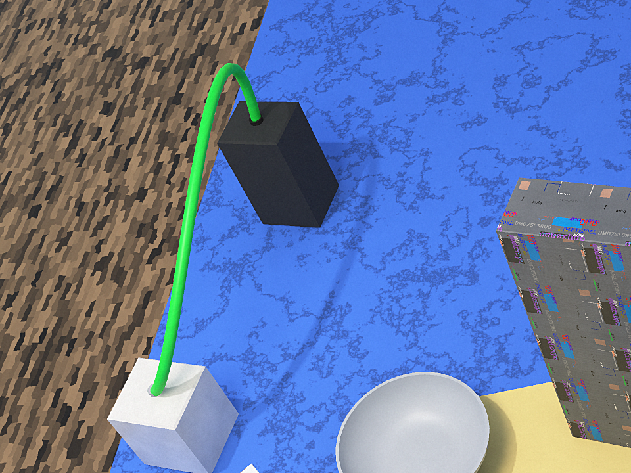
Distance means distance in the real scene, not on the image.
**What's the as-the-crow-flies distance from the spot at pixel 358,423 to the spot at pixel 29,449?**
57.2 inches

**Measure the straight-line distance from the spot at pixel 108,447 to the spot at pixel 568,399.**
58.9 inches

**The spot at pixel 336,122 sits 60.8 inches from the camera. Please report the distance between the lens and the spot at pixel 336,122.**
60.8 inches

